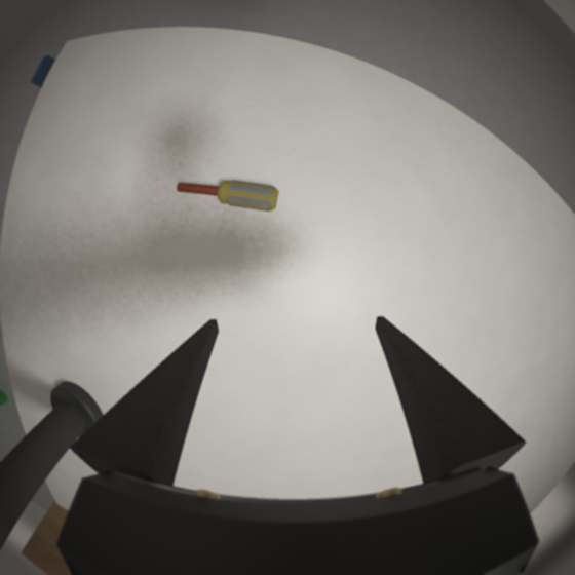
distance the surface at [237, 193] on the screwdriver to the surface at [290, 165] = 6 cm.
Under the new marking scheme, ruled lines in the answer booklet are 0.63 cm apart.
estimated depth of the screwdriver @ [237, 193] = 20 cm.
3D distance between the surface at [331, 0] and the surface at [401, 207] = 175 cm.
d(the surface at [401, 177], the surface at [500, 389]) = 34 cm.
